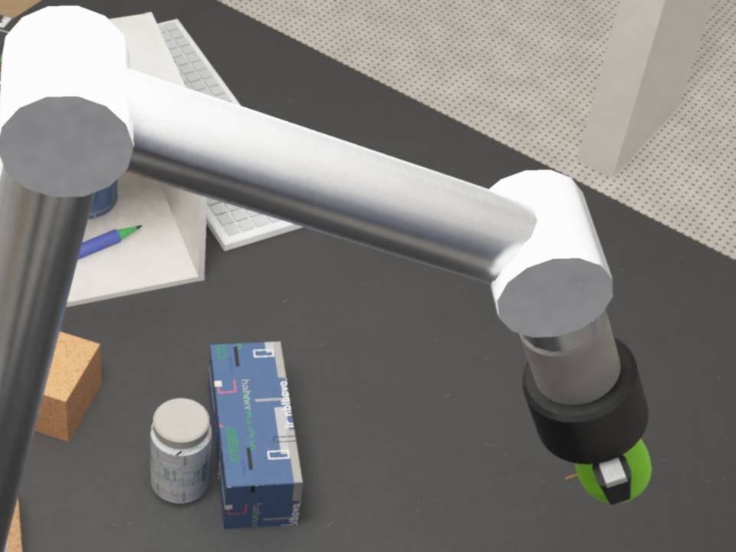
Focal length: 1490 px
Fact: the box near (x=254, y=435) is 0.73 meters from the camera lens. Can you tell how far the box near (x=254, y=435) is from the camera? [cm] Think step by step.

Distance from the camera ≈ 73.0 cm (as stated)
No estimate is needed, so the answer is 73.0 cm.
